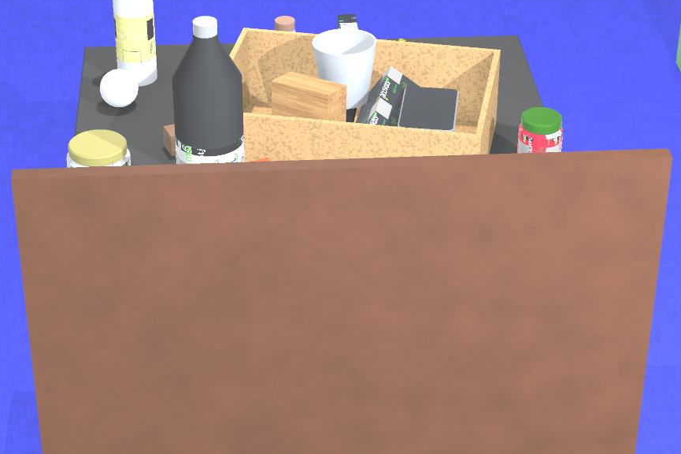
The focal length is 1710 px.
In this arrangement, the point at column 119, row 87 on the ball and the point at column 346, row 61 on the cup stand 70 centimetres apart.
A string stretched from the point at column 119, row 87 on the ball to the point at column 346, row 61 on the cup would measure 70 centimetres.
